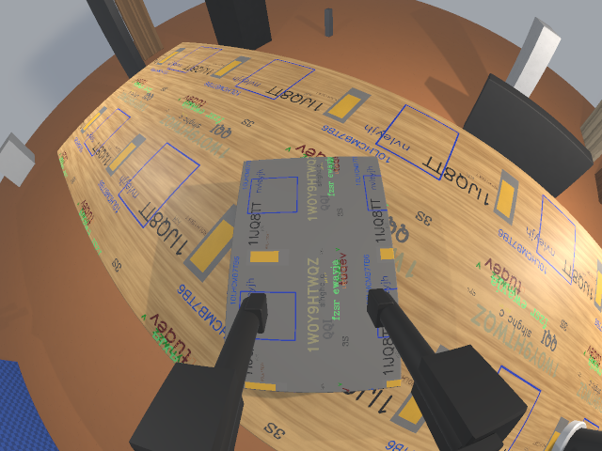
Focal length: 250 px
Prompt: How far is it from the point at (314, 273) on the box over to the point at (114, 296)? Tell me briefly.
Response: 1.147 m

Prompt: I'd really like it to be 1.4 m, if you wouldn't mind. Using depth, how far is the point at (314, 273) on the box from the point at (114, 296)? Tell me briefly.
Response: roughly 1.147 m

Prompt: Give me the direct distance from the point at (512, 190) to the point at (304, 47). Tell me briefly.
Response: They're about 1.912 m apart.

